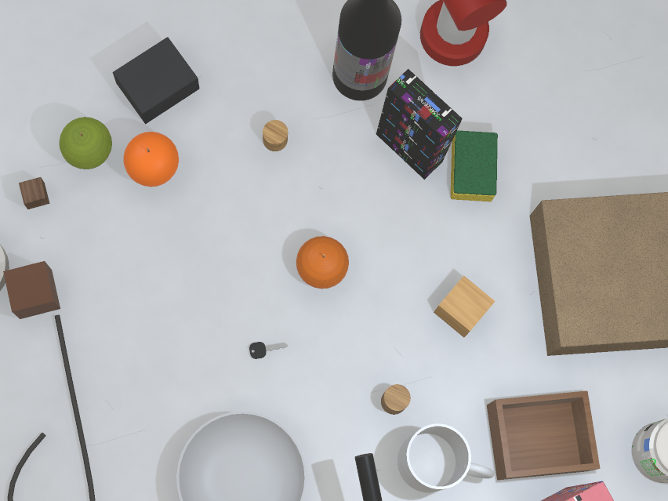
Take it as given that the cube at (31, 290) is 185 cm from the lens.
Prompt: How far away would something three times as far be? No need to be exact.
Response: 555 cm

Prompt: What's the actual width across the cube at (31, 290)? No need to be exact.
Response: 7 cm

